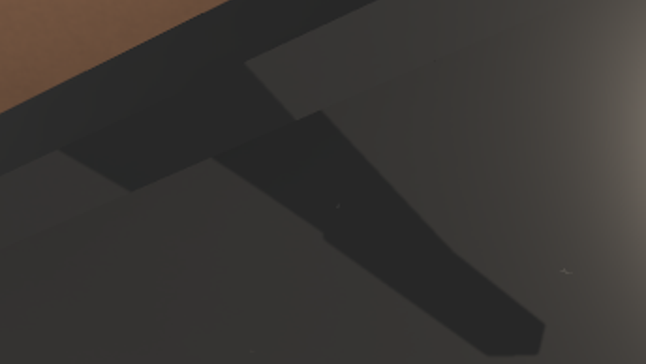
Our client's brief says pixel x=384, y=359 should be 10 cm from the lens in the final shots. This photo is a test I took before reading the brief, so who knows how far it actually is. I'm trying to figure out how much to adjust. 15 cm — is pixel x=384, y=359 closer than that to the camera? Yes
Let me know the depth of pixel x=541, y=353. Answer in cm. 11.7 cm
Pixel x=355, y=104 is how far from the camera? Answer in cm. 8.8 cm
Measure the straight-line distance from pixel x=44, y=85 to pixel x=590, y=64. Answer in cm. 5.9 cm
